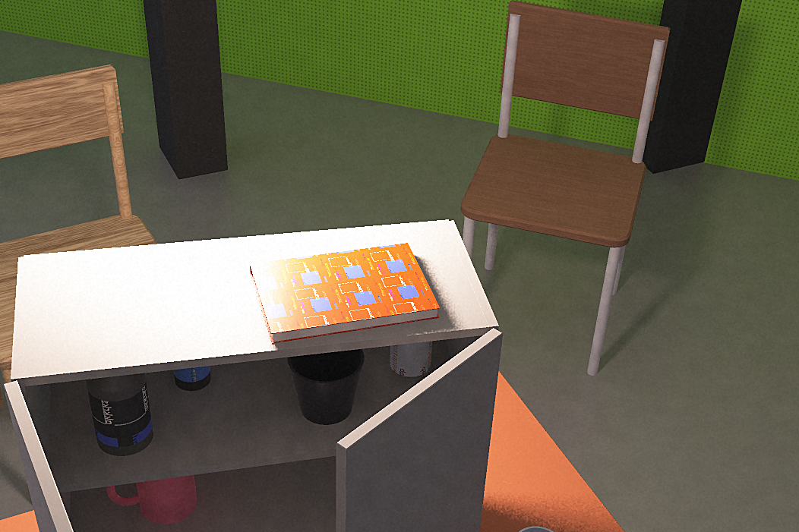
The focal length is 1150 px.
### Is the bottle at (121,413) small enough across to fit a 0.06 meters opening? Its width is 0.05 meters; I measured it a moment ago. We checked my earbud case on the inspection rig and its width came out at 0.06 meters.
yep

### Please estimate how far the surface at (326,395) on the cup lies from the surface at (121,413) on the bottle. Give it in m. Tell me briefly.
Straight line: 0.19 meters.

